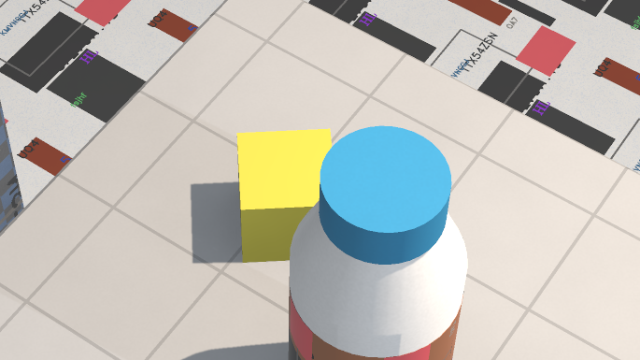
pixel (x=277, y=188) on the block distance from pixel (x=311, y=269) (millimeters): 84
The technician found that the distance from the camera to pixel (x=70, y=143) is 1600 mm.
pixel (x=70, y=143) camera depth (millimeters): 1600
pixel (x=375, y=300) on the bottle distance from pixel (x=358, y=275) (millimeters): 7
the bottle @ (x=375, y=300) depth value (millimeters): 361
